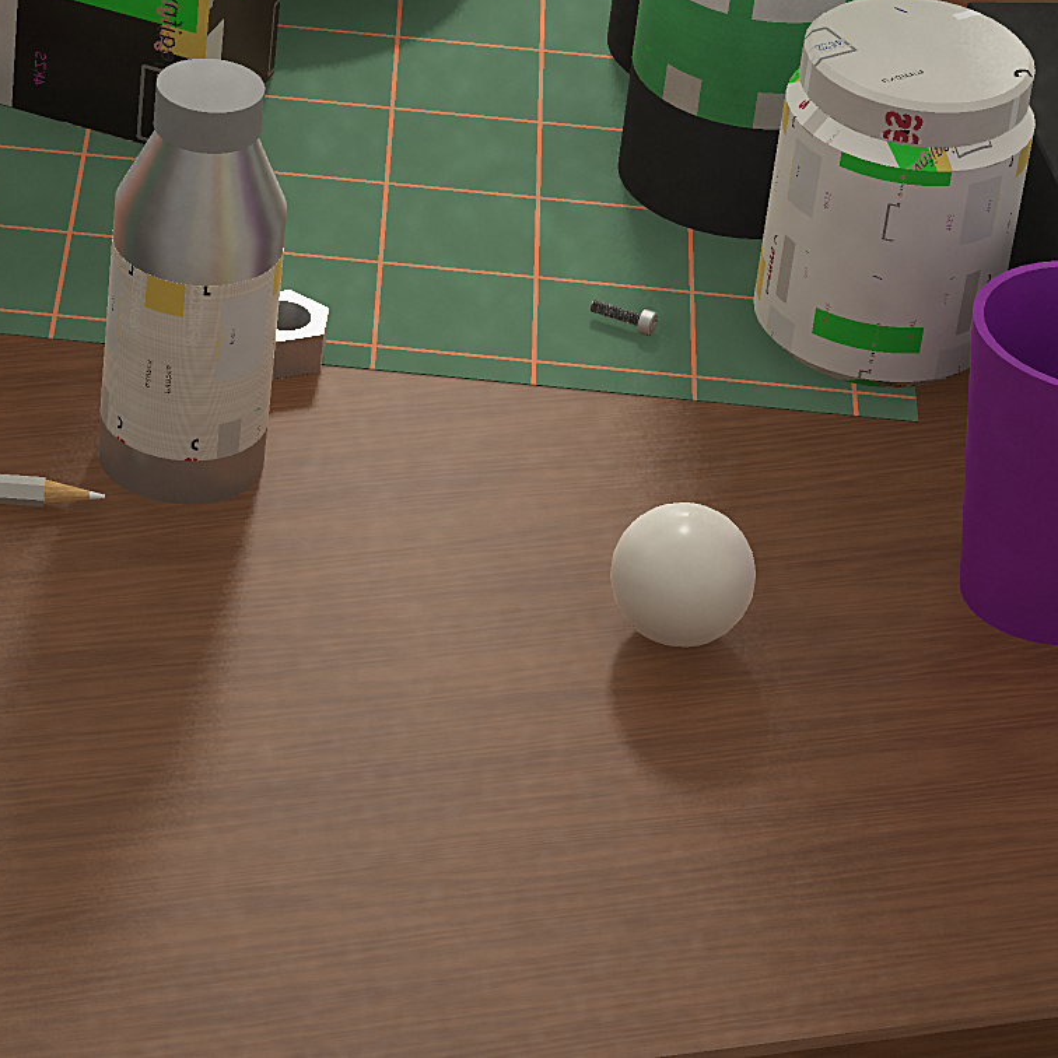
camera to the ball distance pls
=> 132 centimeters.
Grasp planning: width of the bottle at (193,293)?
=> 5 centimeters.
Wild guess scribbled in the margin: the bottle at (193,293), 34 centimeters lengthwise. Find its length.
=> 13 centimeters.
